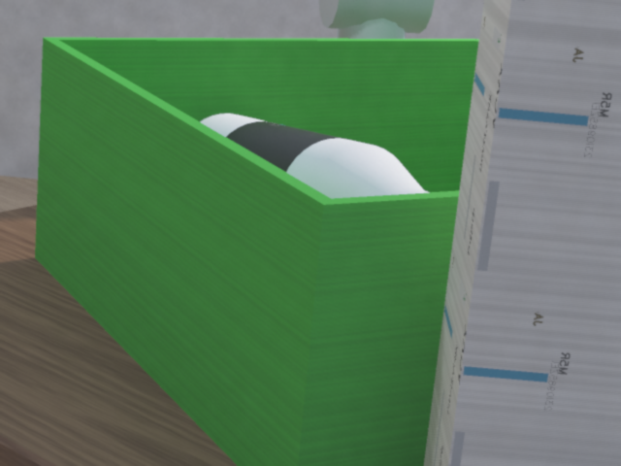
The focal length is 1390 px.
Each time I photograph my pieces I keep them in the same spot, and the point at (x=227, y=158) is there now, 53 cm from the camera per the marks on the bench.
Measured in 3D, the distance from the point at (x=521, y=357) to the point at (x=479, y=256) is 3.5 cm.
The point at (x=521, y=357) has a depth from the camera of 42.5 cm.
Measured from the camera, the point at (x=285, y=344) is 49.7 cm away.
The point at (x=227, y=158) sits 53 cm from the camera.
